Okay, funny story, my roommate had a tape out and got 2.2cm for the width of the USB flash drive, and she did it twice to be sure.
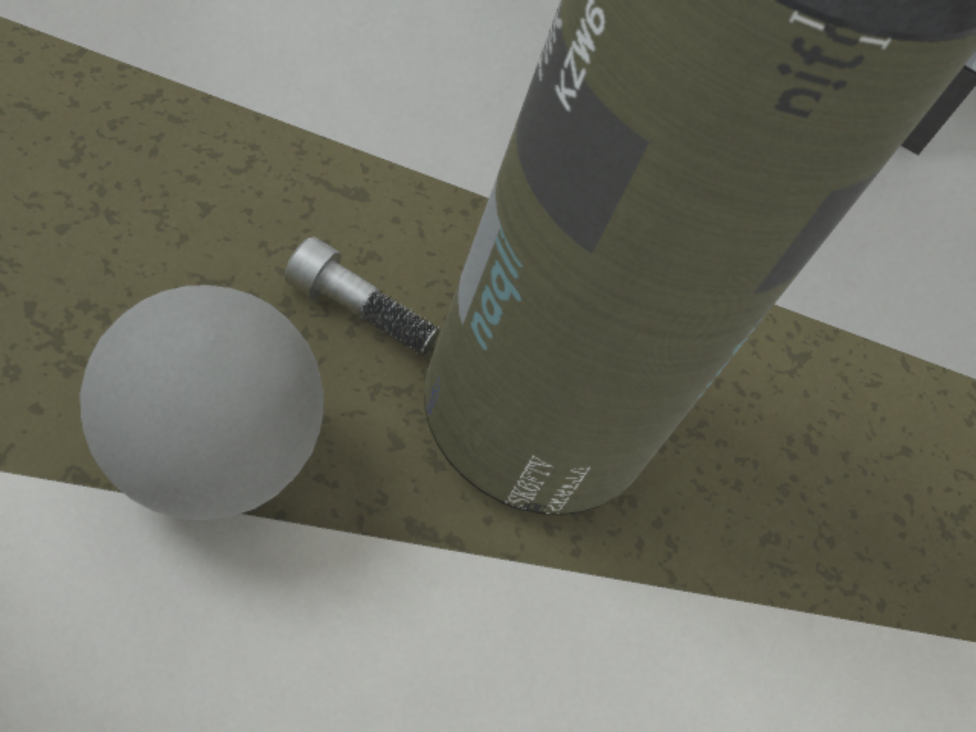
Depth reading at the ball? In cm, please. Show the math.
True span: about 4.1 cm
Edge pixels: (118, 486), (286, 318)
Span in the image = sqrt((286 - 118)^2 + (486 - 318)^2) = 238 px
Focal length: about 1010 px
Depth = focal length * true span / span in the image = 1010 * 4.1 / 238 = 17.4 cm
